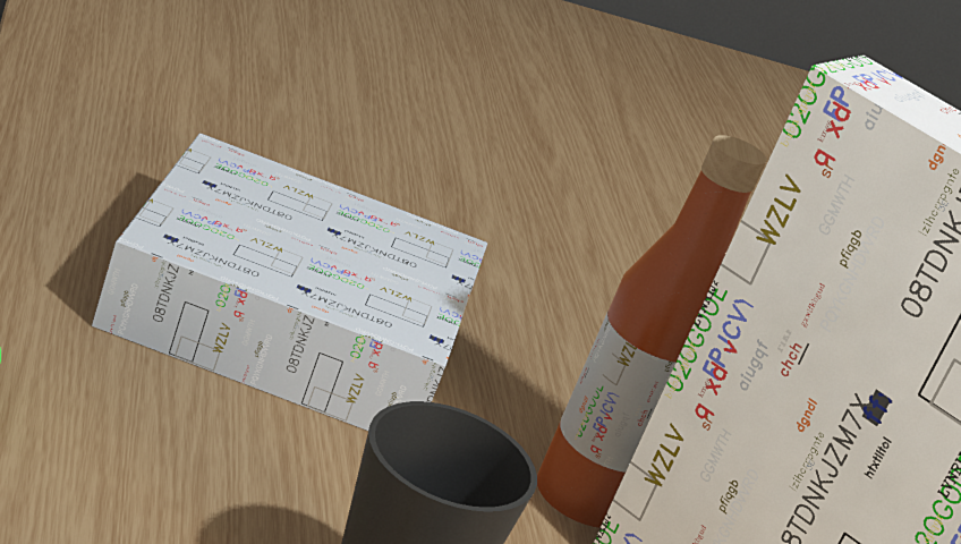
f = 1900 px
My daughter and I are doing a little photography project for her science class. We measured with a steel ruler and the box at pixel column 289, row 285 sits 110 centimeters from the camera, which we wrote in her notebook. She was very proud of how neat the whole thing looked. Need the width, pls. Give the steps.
Depth ~ 110.0 cm (your figure)
Edges: (131, 224), (451, 345)
Span in pixels = sqrt((451 - 131)**2 + (345 - 224)**2) = 342 px
Real span = depth * span in pixels / focal length = 110.0 * 342 / 1900 = 19.8 cm
